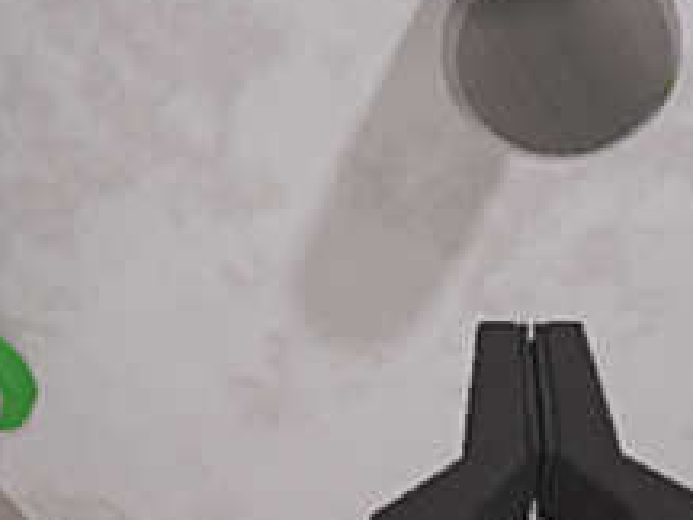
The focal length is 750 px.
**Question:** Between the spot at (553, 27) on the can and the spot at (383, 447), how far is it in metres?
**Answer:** around 0.338 metres

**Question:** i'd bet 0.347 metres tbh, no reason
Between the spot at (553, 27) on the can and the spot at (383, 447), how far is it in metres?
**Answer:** around 0.338 metres

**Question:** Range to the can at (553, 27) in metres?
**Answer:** around 0.178 metres

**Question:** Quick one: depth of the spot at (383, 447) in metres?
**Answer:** around 0.464 metres

